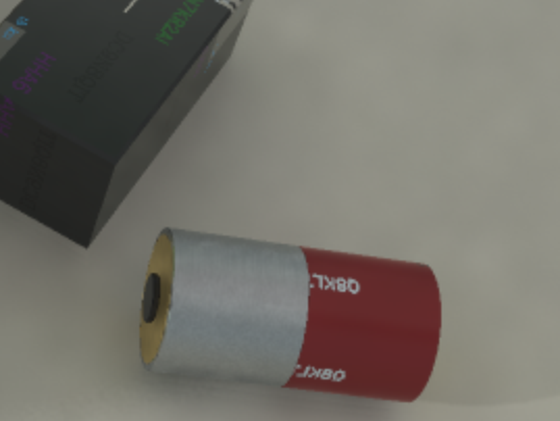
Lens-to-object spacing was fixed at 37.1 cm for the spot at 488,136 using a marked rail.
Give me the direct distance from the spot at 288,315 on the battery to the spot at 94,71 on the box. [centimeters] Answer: 6.1 cm.
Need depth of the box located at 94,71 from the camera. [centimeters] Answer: 31 cm.
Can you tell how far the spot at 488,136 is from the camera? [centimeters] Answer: 37.1 cm.
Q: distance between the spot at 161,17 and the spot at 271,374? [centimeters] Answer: 7.7 cm.
